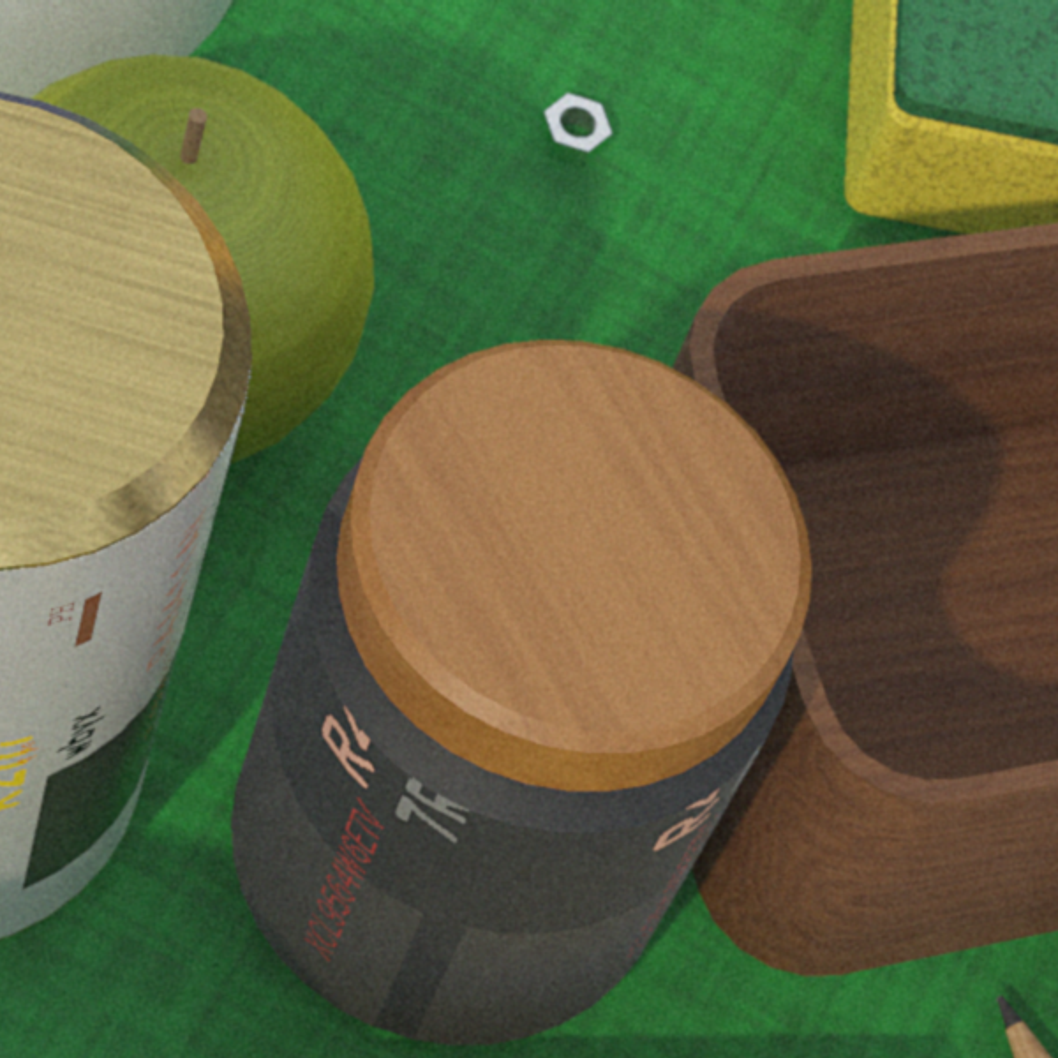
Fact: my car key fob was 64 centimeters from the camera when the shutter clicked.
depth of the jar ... 48.1 centimeters.
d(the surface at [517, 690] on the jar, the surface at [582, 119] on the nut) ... 18.7 centimeters.
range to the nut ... 64 centimeters.
